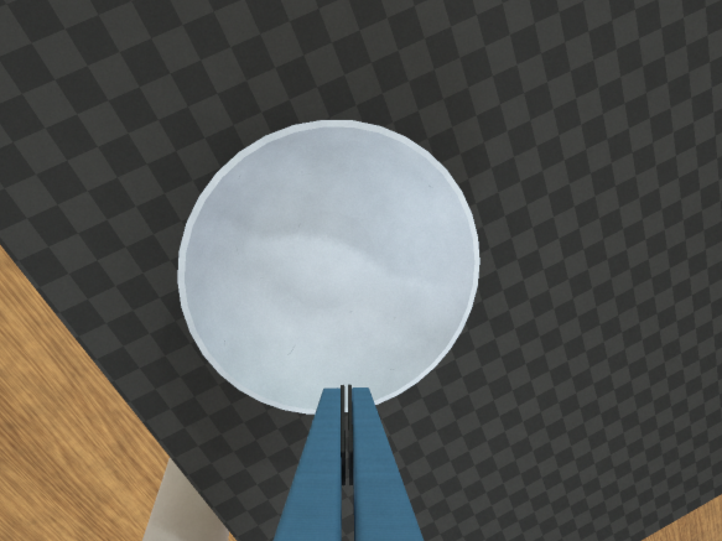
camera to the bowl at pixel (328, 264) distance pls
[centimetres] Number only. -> 24.3
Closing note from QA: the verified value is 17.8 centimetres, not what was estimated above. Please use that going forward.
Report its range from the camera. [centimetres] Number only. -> 17.8
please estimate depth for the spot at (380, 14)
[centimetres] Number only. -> 16
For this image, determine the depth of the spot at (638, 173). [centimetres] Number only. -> 20.7
